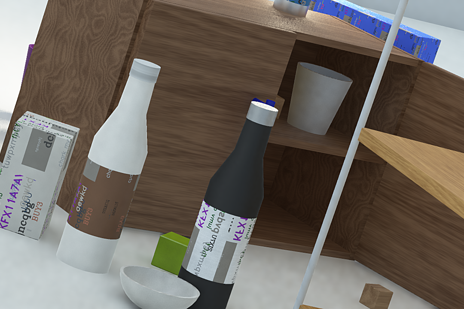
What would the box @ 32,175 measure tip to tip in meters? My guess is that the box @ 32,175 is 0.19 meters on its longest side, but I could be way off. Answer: It's 0.14 meters long.
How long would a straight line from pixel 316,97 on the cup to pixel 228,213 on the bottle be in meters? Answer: Looks like 0.5 meters.
